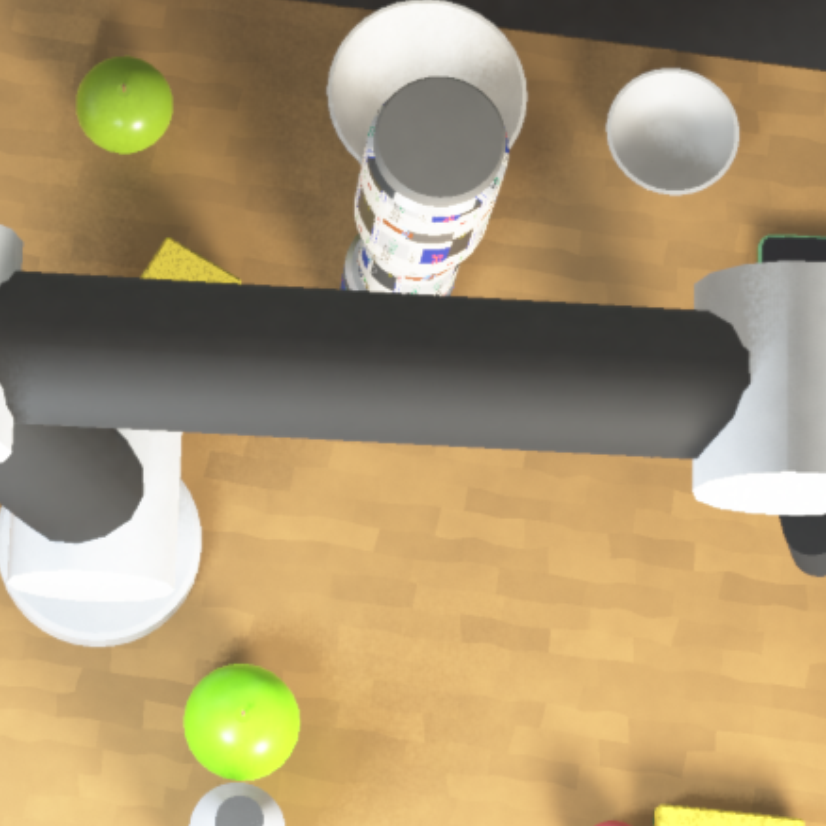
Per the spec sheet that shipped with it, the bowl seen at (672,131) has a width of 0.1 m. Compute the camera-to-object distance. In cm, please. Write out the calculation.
Real size ≈ 10.0 cm, as given
Edges: (608, 131), (738, 131)
Size in the image = 738 - 608 = 130 px
Focal length ≈ 3320 px
Distance = focal length · real size / size in the image = 3320 · 10.0 / 130 = 255.4 cm
